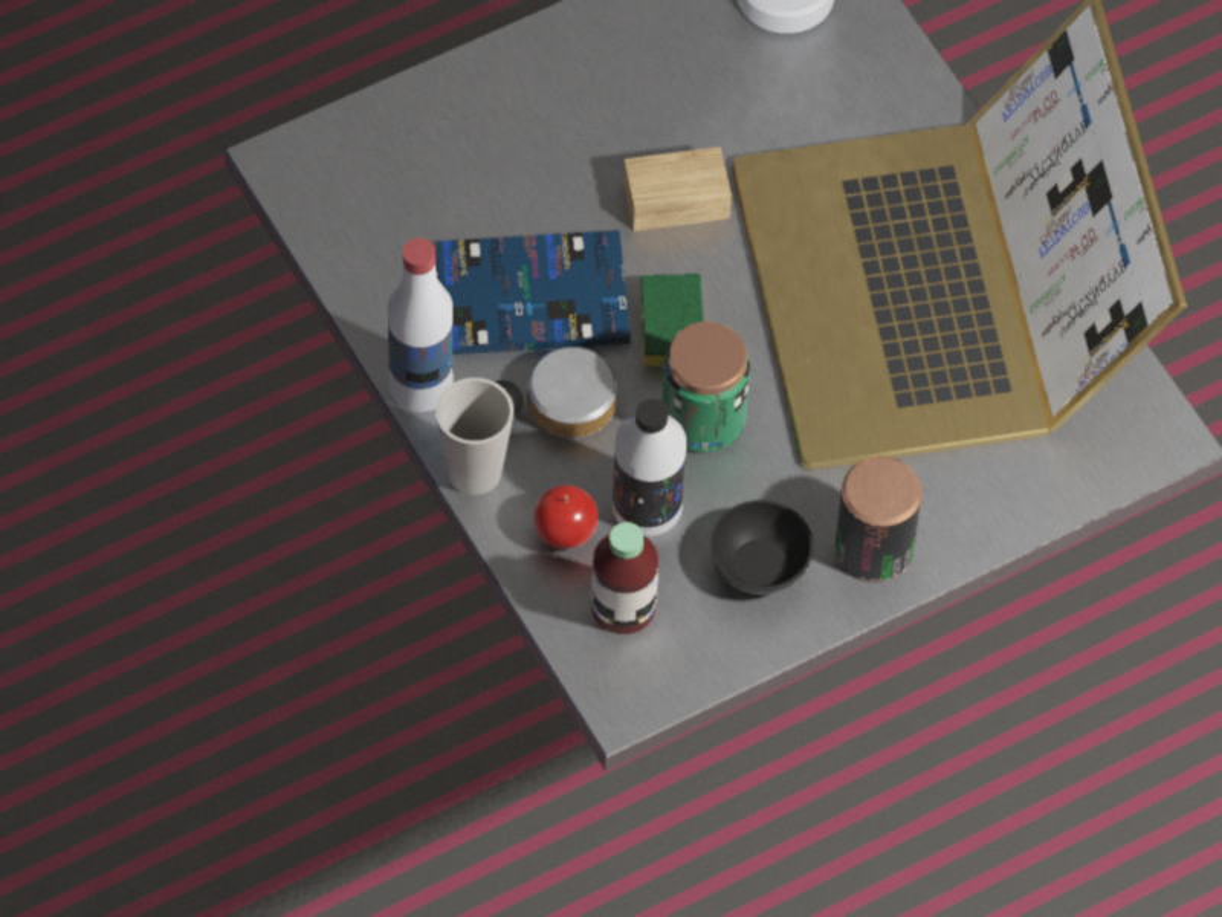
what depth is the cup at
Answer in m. 5.13
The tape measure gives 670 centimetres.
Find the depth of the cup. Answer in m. 6.7
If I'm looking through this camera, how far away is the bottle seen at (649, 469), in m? 6.54
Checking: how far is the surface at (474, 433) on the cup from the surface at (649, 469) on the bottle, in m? 0.27
